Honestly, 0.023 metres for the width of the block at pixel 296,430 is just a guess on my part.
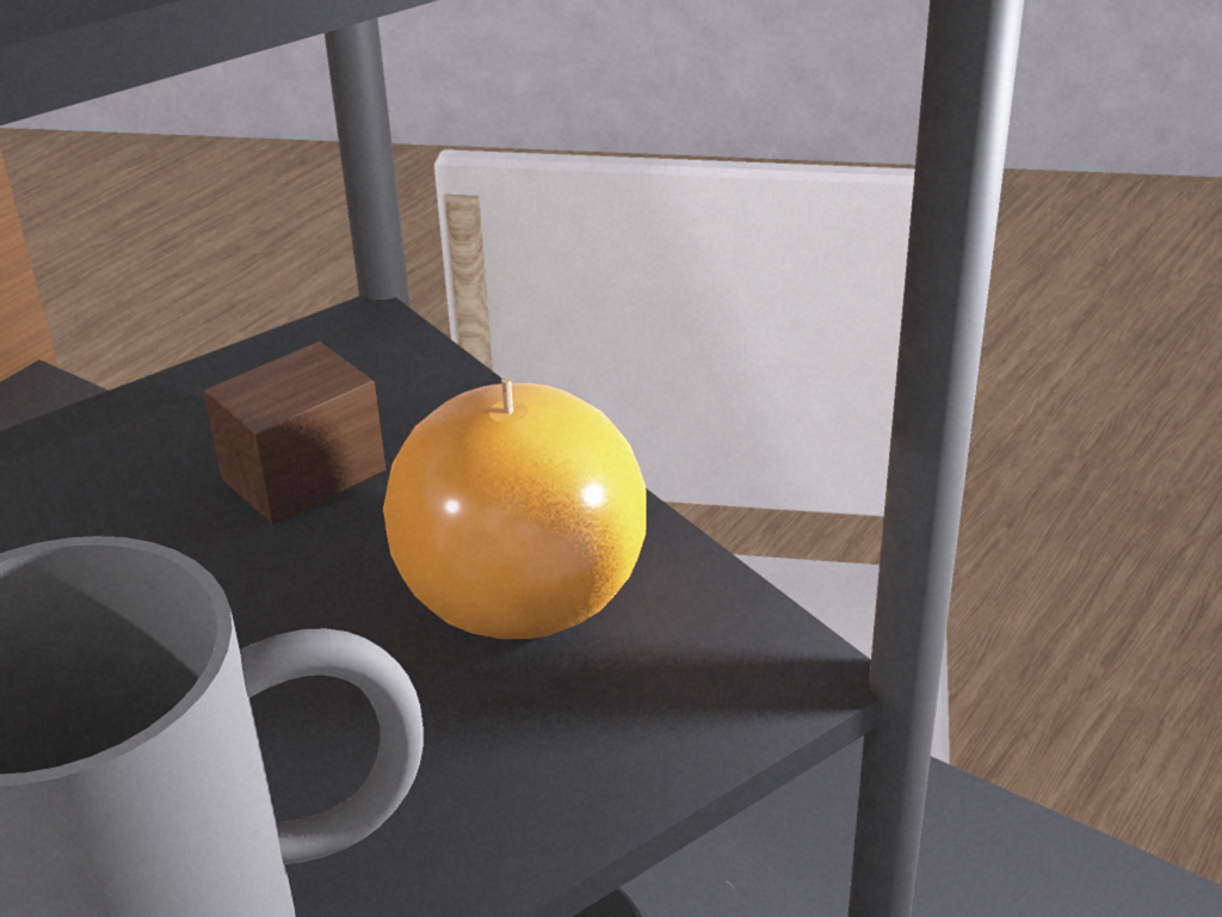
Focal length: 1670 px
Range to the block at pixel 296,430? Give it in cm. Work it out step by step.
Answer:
Actual size ≈ 5.6 cm
Opposite edges: (218, 465), (376, 398)
Apparent size = sqrt((376 - 218)^2 + (465 - 398)^2) = 172 px
Distance from the camera = focal length * actual size / apparent size = 1670 * 5.6 / 172 = 54.4 cm
